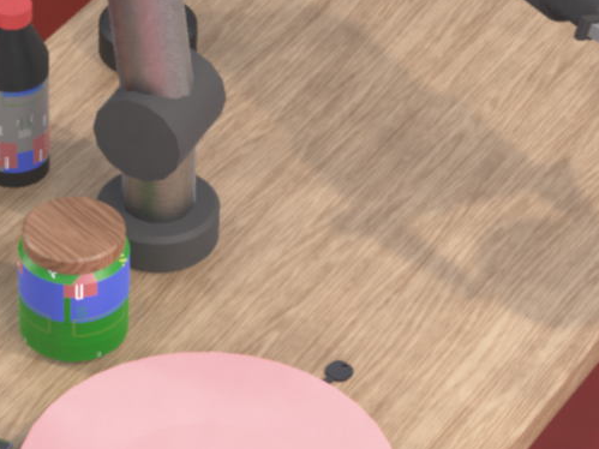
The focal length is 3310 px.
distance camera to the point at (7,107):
2.49 metres
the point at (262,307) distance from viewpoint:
2.44 metres
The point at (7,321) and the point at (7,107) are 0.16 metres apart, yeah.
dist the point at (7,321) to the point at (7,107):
0.16 metres
